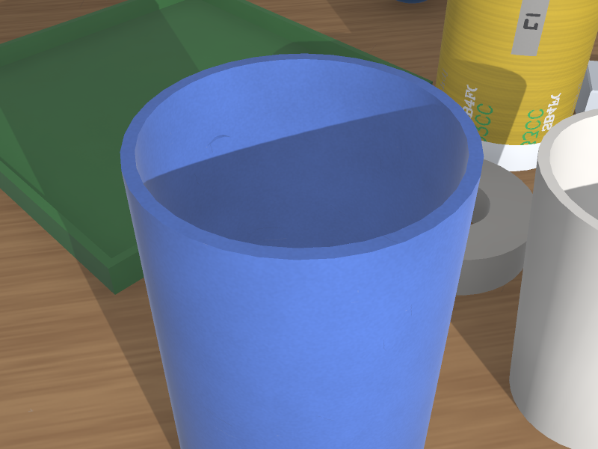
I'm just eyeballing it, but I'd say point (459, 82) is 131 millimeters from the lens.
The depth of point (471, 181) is 135 millimeters.
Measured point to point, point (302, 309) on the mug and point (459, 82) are 216 millimeters apart.
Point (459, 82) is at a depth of 314 millimeters.
